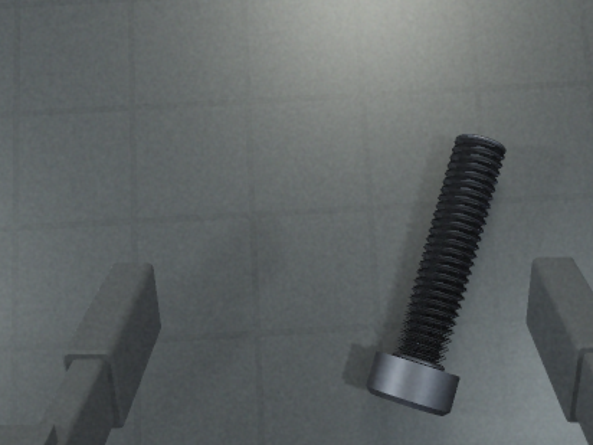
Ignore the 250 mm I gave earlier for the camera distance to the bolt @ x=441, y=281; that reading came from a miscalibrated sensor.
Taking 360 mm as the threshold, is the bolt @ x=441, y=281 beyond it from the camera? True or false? false
